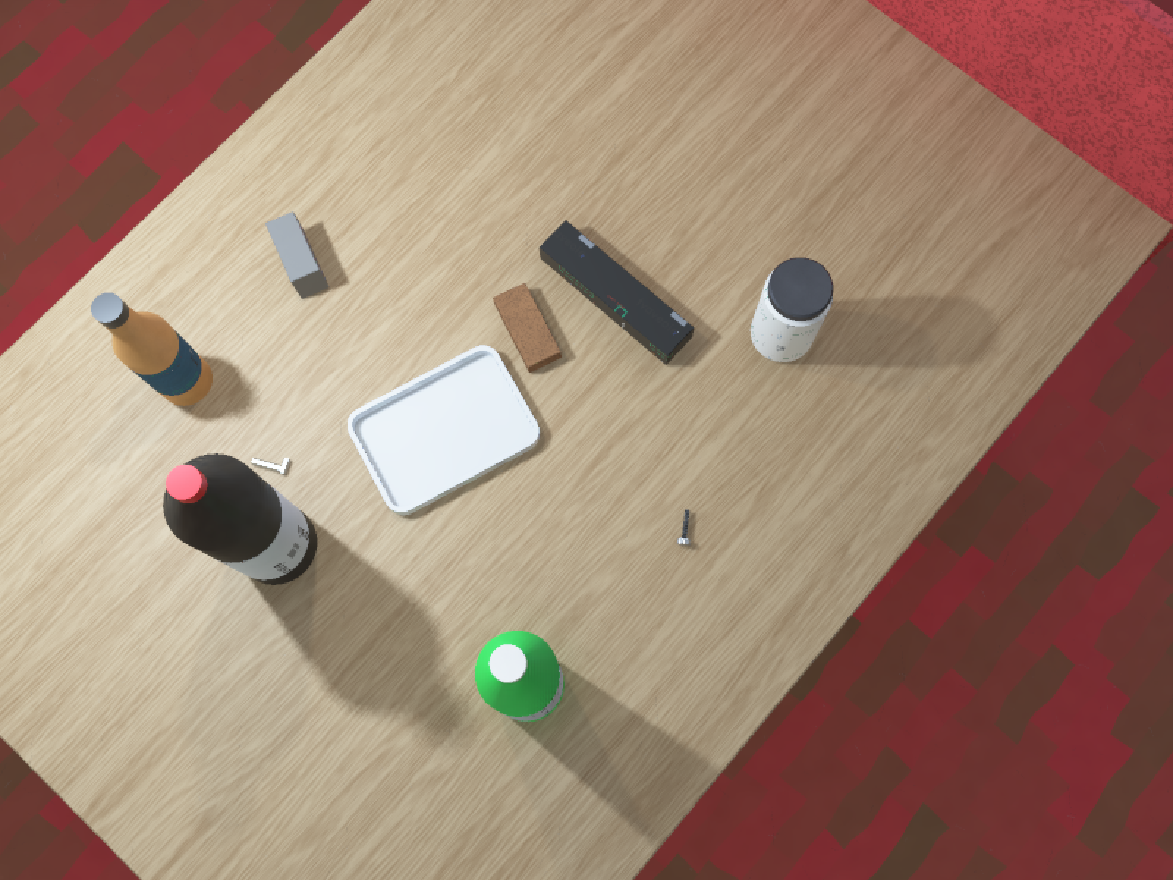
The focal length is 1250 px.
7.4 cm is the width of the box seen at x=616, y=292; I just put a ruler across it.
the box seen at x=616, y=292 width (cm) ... 7.4
